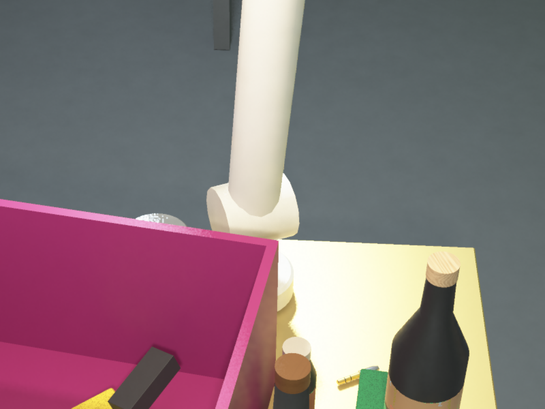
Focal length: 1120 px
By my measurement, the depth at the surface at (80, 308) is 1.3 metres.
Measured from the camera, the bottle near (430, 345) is 1.078 metres away.
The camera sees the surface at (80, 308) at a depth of 1.3 metres.
